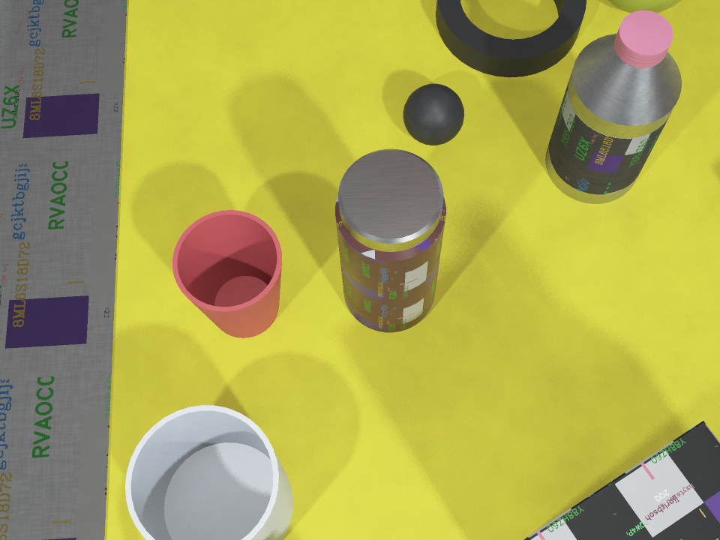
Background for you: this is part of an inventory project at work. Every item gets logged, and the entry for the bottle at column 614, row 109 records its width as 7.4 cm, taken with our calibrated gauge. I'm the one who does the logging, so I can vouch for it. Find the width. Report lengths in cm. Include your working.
True size = 7.4 cm (your figure)
So the width is 7.4 cm.
